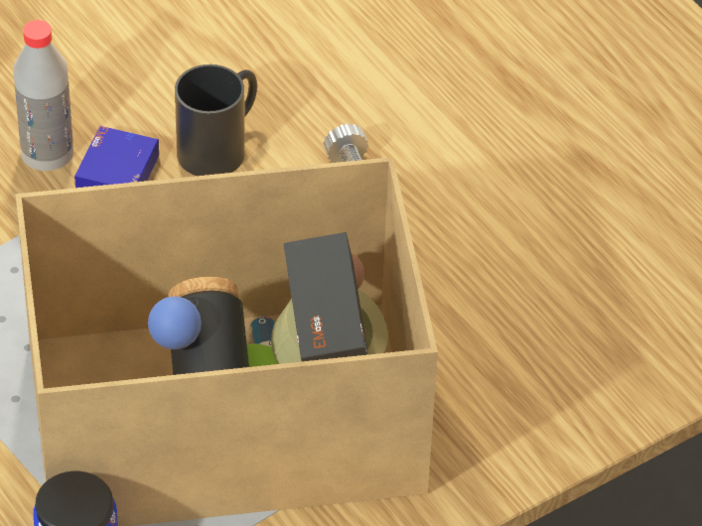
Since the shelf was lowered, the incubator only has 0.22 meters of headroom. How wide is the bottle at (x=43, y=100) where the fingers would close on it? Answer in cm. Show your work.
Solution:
Distance ≈ 315.3 cm
Edges: (16, 97), (68, 93)
Span in pixels = sqrt((68 - 16)^2 + (97 - 93)^2) = 52 px
Focal length ≈ 2920 px
True span = distance * span in pixels / focal length = 315.3 * 52 / 2920 = 5.6 cm
